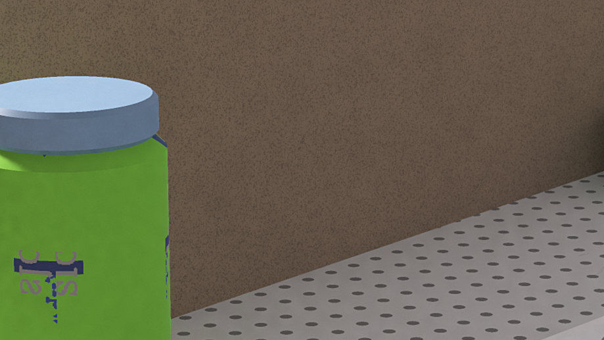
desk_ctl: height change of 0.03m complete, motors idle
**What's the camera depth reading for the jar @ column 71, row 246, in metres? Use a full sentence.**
The depth of the jar @ column 71, row 246 is 0.761 m.

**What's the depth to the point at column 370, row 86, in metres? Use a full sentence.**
The point at column 370, row 86 is at a depth of 1.041 m.

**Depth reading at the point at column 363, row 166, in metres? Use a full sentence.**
The range from the camera to the point at column 363, row 166 is 1.046 m.

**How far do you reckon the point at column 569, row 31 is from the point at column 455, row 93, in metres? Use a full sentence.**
The segment joining the point at column 569, row 31 and the point at column 455, row 93 has a length of 0.101 m.

